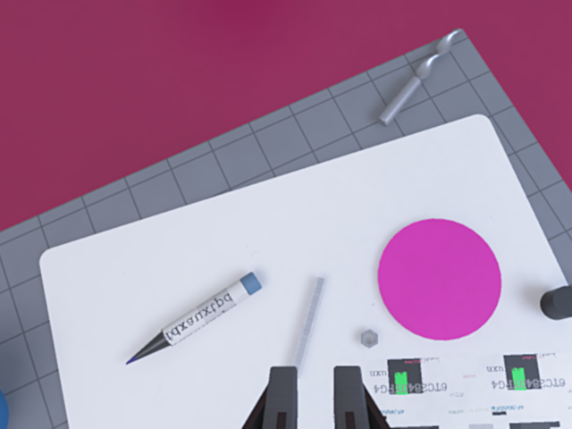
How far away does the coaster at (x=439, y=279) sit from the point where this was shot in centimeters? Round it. 42 cm.
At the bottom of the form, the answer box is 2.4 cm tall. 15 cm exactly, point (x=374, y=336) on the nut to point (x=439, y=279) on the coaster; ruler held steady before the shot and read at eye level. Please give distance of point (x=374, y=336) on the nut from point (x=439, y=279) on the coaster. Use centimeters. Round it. 15 cm.
